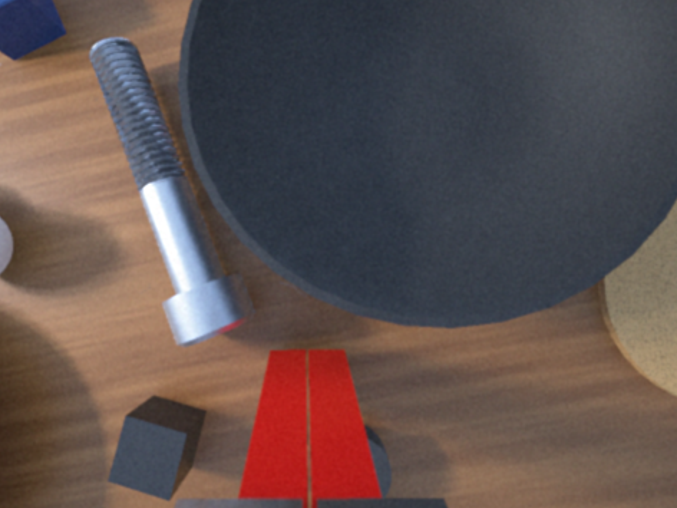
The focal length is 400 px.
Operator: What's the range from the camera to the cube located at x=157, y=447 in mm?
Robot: about 139 millimeters
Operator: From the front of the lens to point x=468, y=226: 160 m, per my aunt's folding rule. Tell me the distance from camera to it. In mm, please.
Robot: I think there's been a mix-up: it looks like 160 millimeters, not 160 m.
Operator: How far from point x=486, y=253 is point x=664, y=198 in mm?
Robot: about 51 millimeters
